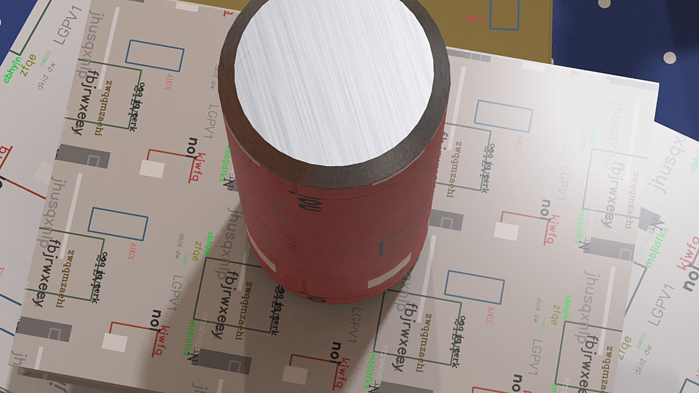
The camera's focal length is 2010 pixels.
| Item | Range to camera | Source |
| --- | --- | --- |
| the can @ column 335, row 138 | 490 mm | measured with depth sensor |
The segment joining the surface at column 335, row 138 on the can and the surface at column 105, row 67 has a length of 178 mm.
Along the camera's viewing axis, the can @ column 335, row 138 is 490 mm out.
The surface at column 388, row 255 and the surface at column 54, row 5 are 196 mm apart.
